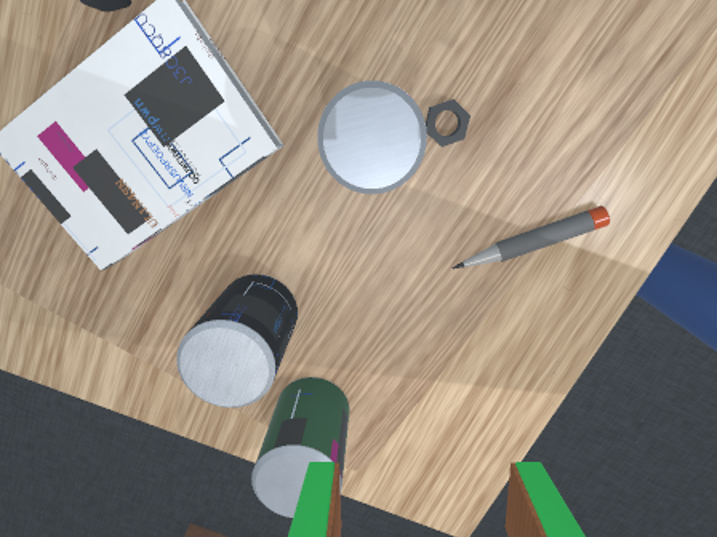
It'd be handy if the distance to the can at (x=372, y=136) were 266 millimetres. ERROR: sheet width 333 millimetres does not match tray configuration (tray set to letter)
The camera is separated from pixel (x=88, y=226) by 400 millimetres.
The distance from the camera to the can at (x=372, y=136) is 278 millimetres.
